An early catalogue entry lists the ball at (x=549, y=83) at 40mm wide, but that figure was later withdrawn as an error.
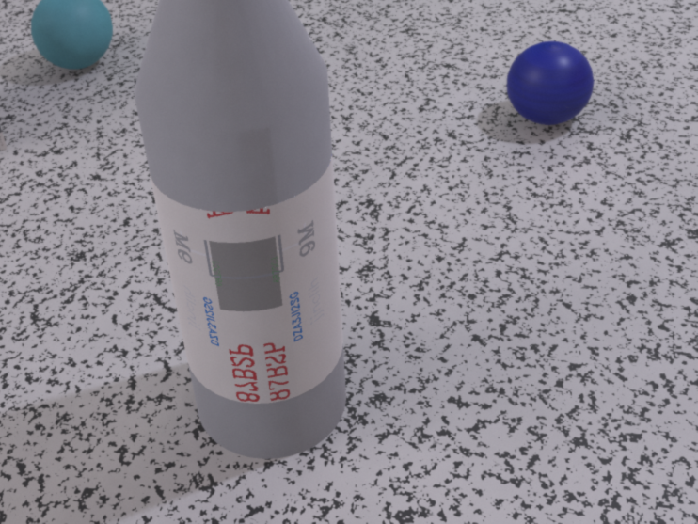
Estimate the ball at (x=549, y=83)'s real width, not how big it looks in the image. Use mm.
55
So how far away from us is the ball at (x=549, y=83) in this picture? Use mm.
604
